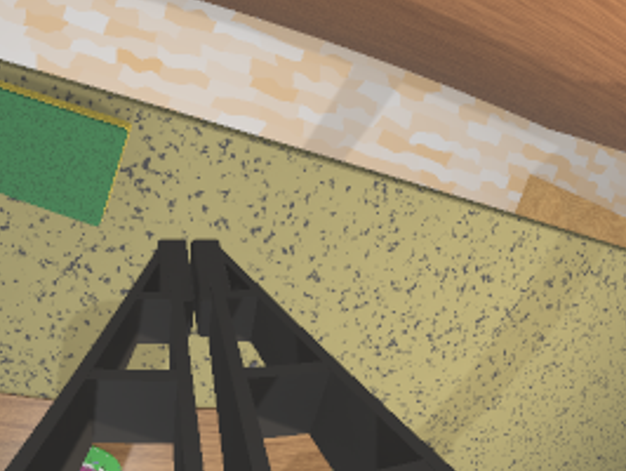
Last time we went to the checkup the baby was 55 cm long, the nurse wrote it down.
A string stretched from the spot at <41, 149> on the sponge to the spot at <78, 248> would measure 9.1 cm.
